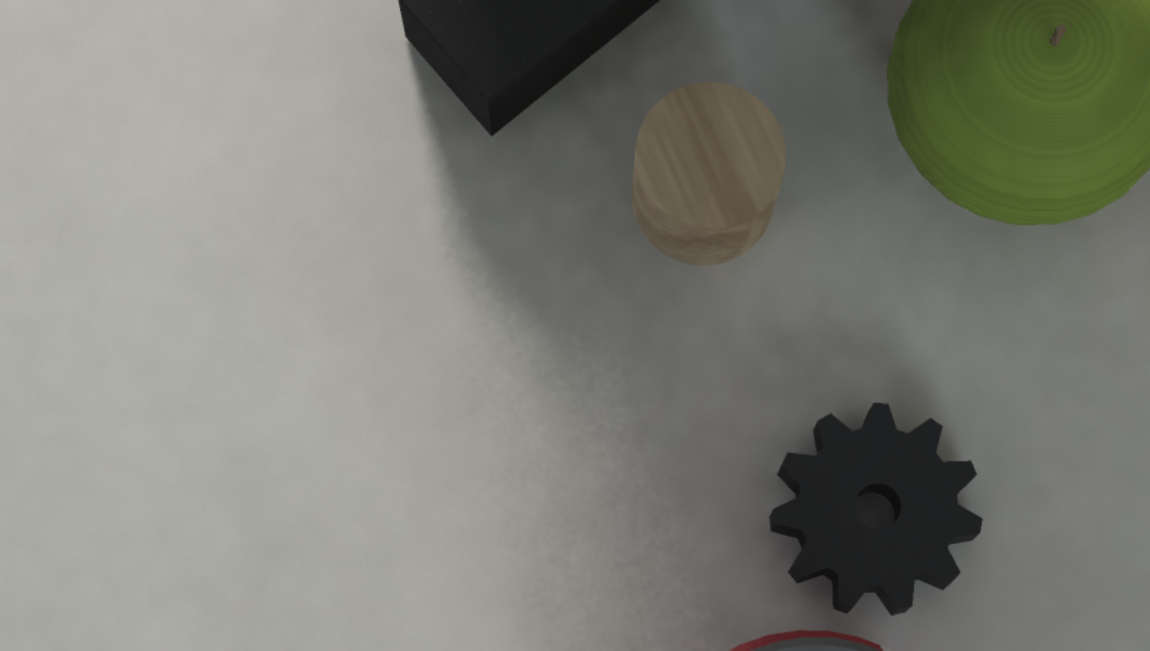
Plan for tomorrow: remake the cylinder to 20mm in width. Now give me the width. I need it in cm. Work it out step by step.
Distance from the camera ≈ 75.0 cm
Edge pixels: (635, 159), (779, 188)
Span in pixels = √((779 − 635)² + (188 − 159)²) = 147 px
Focal length ≈ 2870 px
True span = distance from the camera × span in pixels / focal length = 75.0 × 147 / 2870 = 3.8 cm
